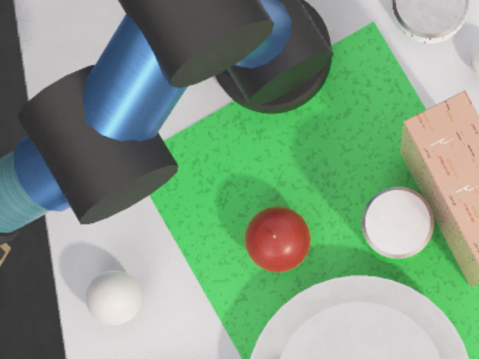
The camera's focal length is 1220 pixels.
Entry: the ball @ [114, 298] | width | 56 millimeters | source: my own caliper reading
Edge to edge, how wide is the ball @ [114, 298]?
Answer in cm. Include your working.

Actual size ≈ 5.6 cm (your figure)
No estimate is needed, so the answer is 5.6 cm.
